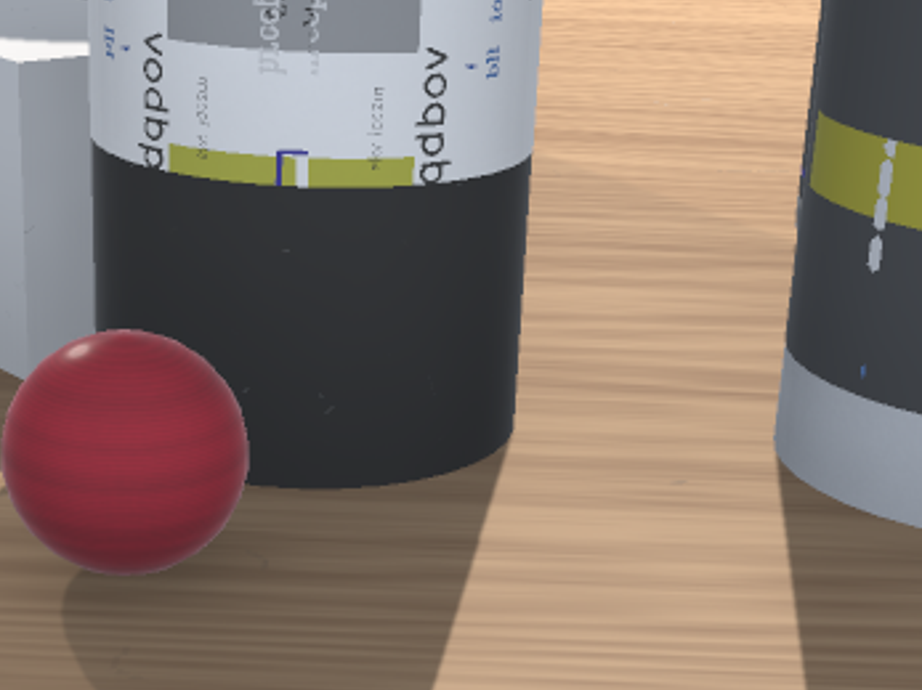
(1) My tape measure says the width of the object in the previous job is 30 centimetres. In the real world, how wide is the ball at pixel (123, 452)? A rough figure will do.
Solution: roughly 3 centimetres
